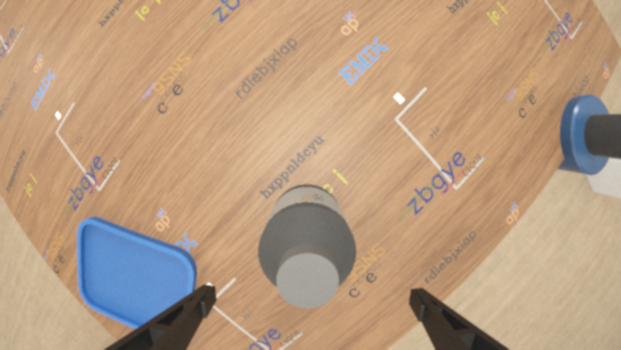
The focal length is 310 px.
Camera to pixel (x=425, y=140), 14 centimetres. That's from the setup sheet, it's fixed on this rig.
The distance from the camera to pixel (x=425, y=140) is 14 centimetres.
